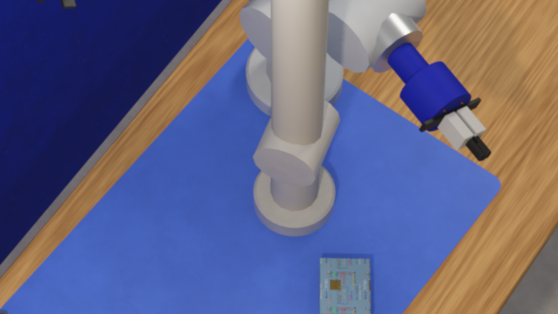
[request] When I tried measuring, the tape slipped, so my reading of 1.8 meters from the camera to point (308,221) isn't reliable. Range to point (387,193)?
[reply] 2.42 meters
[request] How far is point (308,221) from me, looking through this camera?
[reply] 2.36 meters
